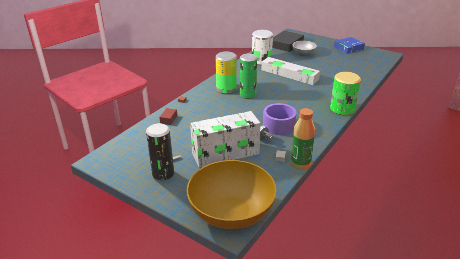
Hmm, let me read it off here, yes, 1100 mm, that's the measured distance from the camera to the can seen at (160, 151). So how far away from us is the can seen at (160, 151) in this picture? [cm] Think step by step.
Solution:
Depth = 110.0 cm (from the question)
No estimate is needed, so the answer is 110.0 cm.
